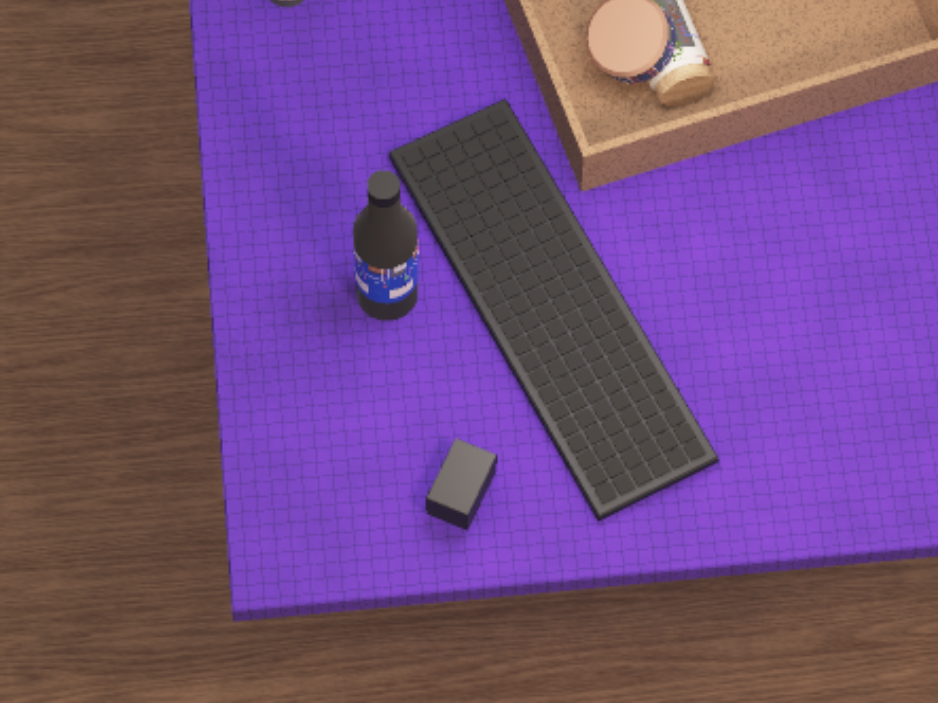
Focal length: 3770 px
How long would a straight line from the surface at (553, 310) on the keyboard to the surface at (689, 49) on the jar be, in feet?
Estimated: 1 ft.

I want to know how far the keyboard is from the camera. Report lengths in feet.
Estimated at 11.9 ft.

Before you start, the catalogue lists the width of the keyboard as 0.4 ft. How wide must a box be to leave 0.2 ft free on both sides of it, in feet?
It works out to 0.8 ft.

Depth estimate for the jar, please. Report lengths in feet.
It's 11.8 ft away.

